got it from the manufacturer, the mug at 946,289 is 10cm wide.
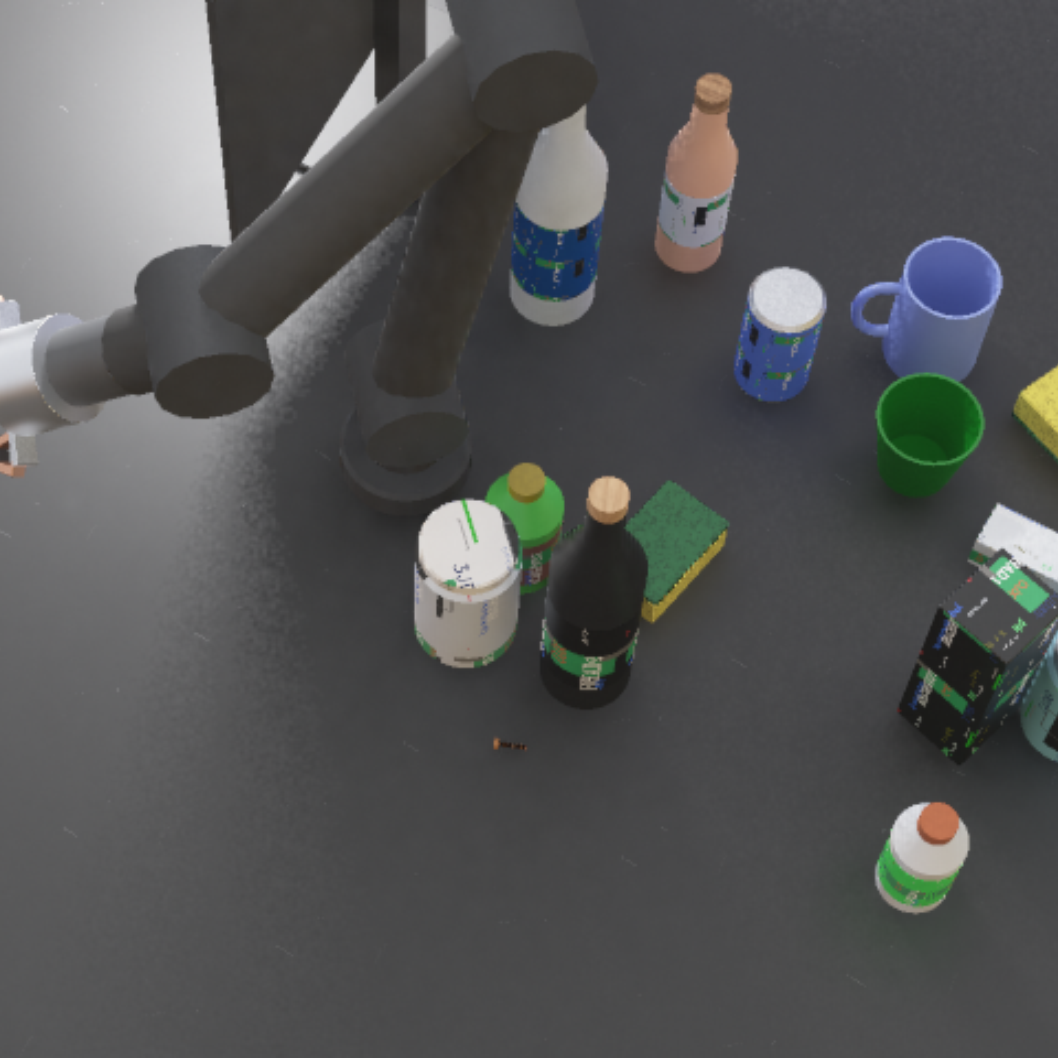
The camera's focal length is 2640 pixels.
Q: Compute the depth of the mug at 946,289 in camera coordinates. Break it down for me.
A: Real size = 10.0 cm (as stated)
Edge pixels: (886, 356), (994, 265)
Size in pixels = √((994 − 886)² + (356 − 265)²) = 141 px
Distance from the camera = focal length × real size / size in pixels = 2640 × 10.0 / 141 = 187.2 cm
